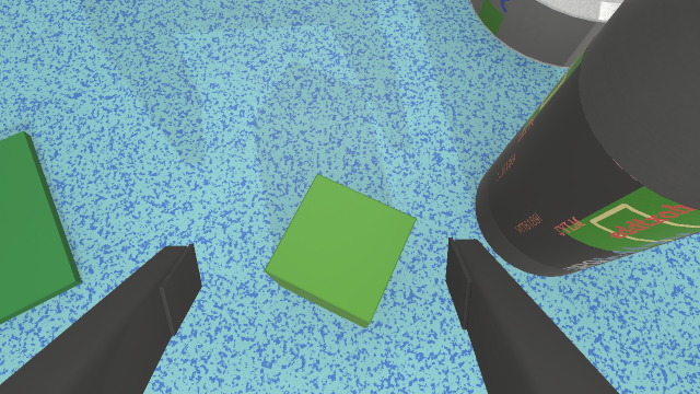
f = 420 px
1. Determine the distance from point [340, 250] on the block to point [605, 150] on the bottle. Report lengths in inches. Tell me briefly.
Roughly 2.7 inches in a straight line.
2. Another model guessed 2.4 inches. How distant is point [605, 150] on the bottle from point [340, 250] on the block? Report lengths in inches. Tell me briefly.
Estimated: 2.7 inches.
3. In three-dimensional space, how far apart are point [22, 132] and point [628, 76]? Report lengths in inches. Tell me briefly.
Close to 7.7 inches.
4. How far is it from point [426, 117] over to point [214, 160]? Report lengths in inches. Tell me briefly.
Roughly 3.3 inches.
